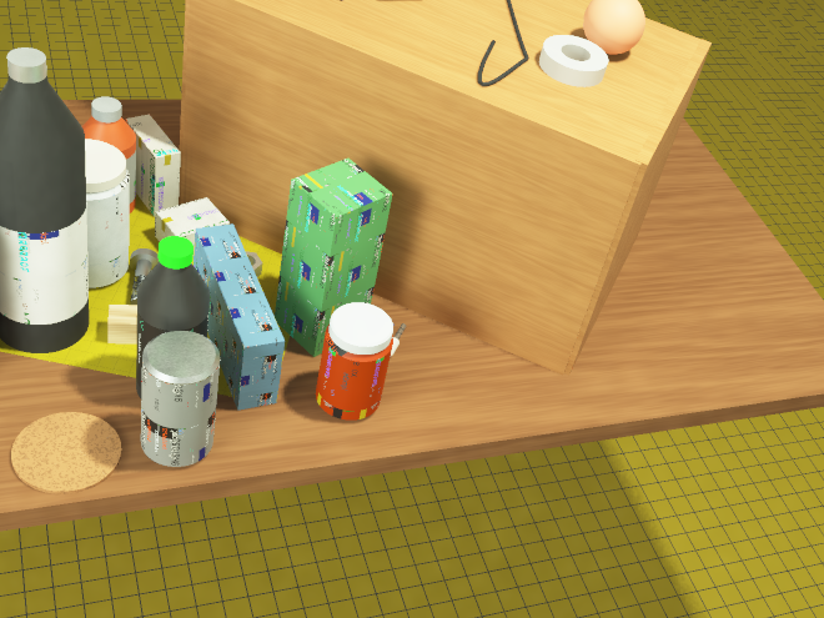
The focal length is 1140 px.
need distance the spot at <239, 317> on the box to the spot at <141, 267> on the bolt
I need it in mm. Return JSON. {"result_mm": 183}
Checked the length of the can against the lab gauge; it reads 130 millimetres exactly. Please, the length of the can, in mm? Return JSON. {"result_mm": 130}
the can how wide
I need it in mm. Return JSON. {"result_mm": 64}
